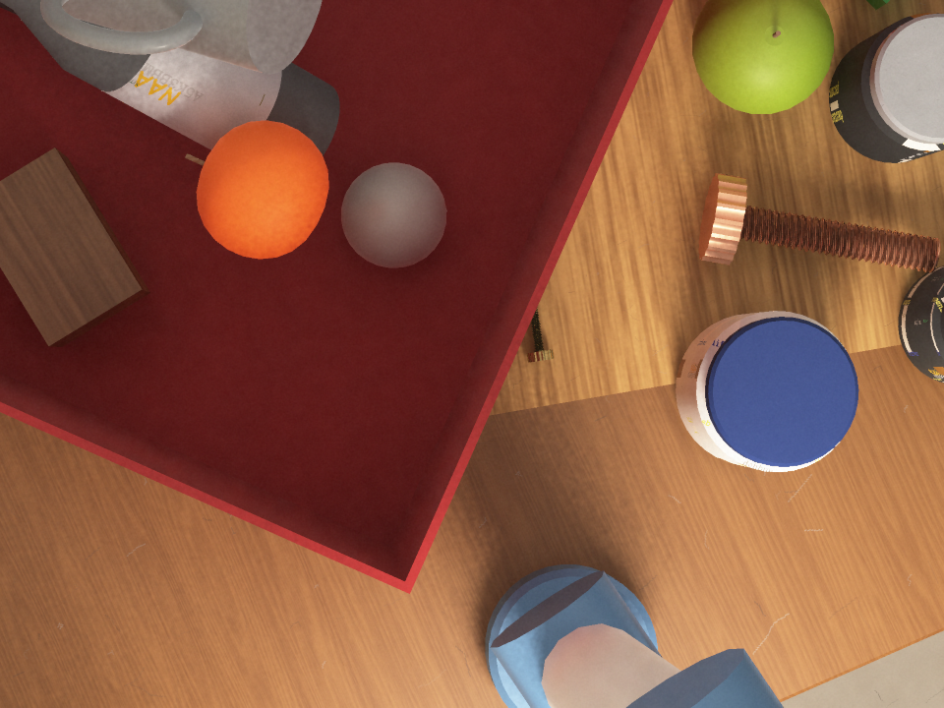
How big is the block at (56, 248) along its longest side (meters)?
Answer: Approximately 0.09 m.
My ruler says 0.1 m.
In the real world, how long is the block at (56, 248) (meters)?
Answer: 0.1 m.
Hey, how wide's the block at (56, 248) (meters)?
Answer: Approximately 0.07 m.
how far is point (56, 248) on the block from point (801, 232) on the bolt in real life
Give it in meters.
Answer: Approximately 0.44 m.
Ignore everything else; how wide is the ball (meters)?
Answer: Approximately 0.06 m.
